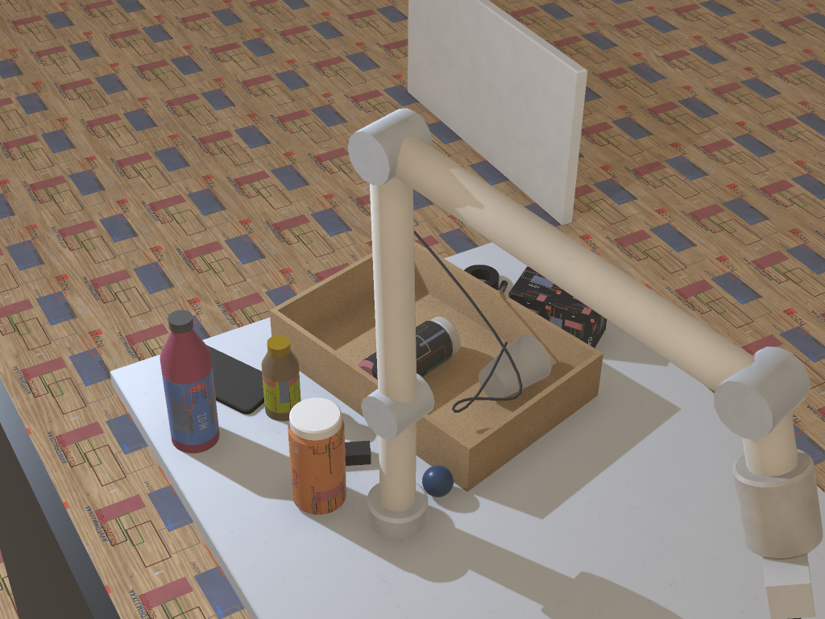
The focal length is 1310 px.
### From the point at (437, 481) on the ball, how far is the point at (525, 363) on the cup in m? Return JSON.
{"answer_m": 0.23}

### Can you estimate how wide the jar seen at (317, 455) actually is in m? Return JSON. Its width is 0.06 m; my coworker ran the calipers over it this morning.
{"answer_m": 0.06}

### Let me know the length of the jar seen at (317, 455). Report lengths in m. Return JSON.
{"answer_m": 0.14}

